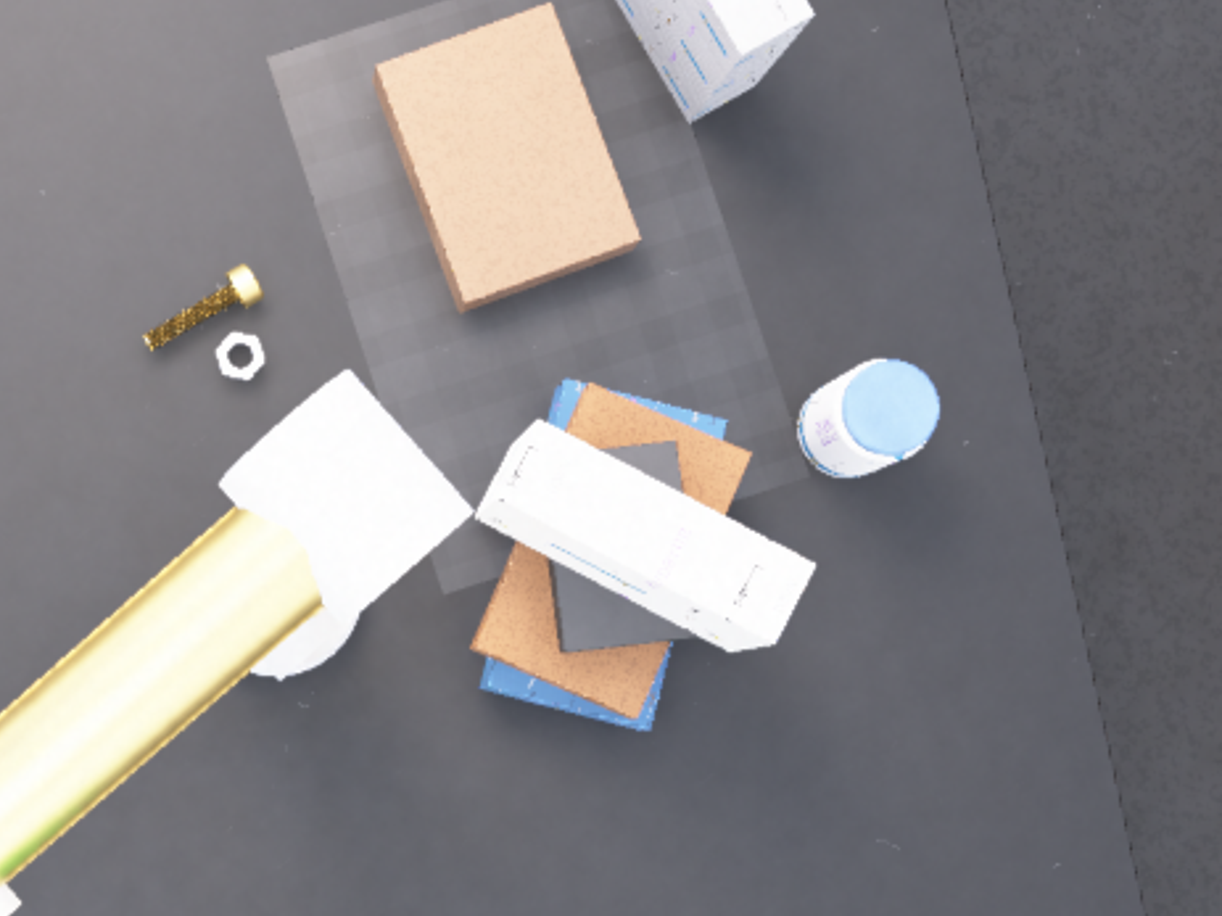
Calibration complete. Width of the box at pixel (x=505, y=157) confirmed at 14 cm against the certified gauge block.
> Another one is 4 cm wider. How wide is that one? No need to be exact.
18 cm
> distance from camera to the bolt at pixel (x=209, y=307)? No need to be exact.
approx. 211 cm
